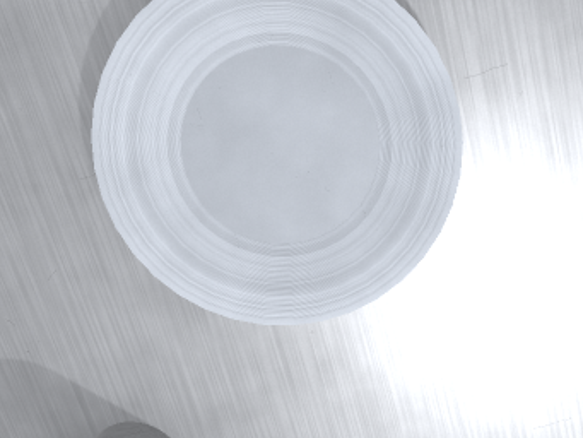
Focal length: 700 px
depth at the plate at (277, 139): 31.9cm.
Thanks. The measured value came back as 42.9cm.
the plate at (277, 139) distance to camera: 42.9cm.
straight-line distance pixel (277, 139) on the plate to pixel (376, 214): 7.6cm.
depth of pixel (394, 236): 42.6cm.
